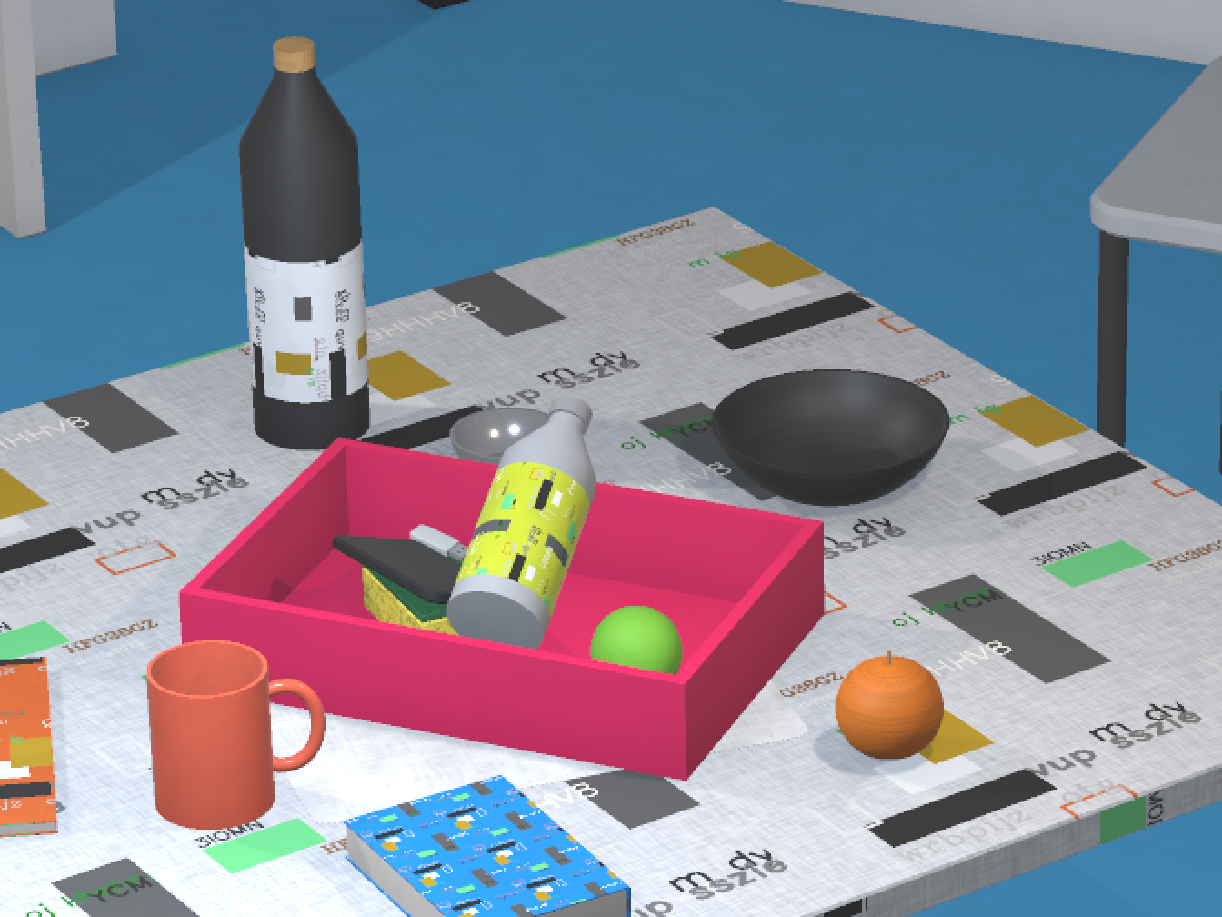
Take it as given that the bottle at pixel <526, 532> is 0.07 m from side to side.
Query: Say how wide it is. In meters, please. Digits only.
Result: 0.07
